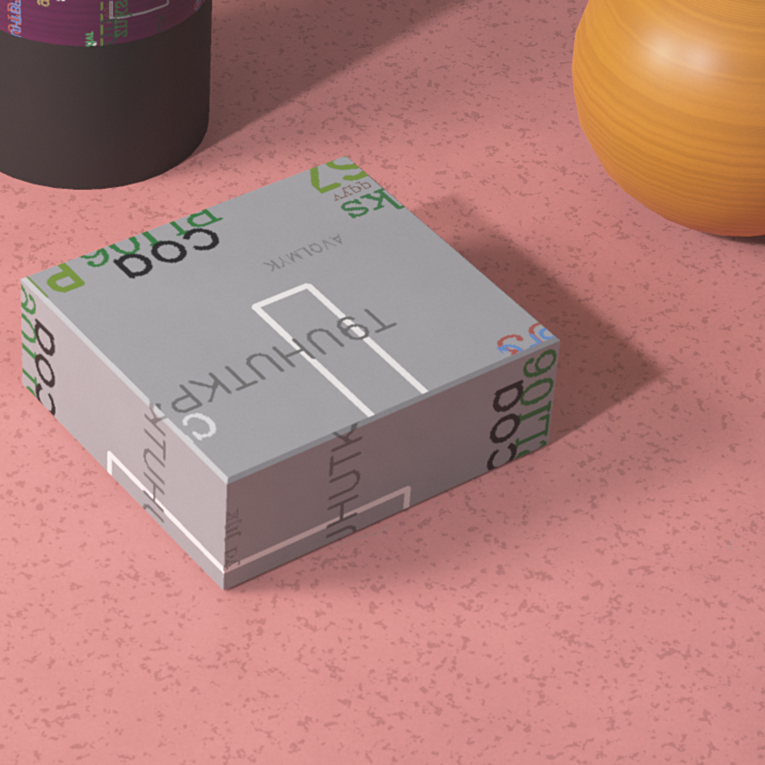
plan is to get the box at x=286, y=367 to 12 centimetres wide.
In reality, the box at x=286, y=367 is 9 centimetres wide.
